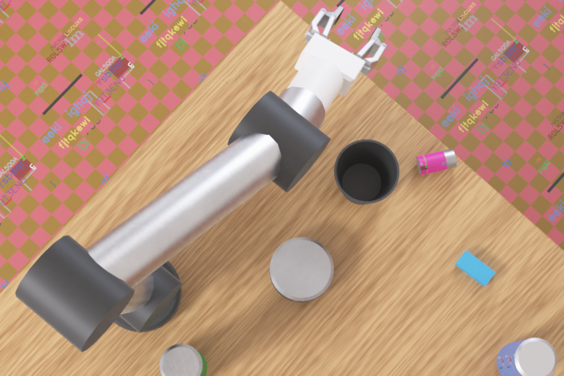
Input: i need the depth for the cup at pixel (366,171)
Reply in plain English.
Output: Its depth is about 175 centimetres.
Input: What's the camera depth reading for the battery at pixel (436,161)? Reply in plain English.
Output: The camera is 173 centimetres from the battery at pixel (436,161).
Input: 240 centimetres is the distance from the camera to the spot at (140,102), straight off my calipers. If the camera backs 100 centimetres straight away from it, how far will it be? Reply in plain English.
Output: It works out to 340 centimetres.
